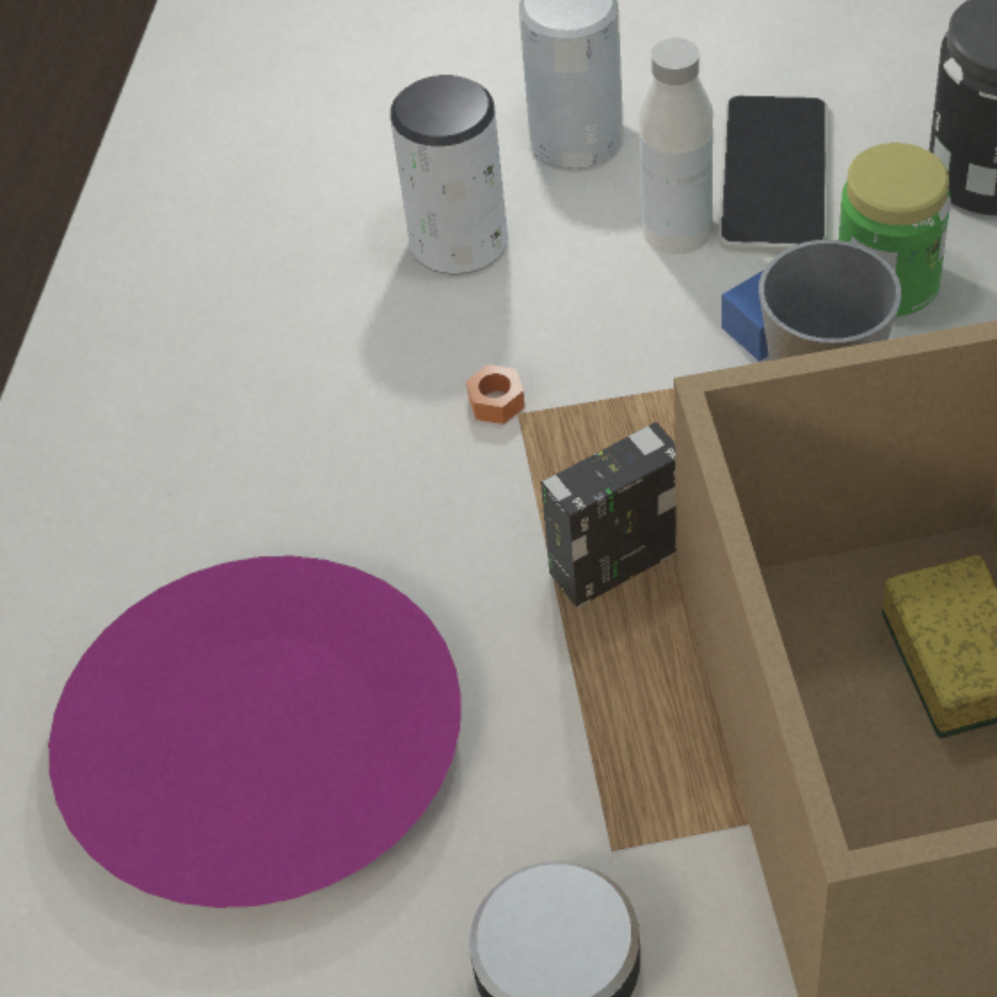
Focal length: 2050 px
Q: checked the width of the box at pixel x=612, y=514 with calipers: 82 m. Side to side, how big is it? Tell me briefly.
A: Roughly 82 mm. The 82 m figure must have the wrong number or unit.
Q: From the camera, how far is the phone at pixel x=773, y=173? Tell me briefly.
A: I'd say 1410 mm.
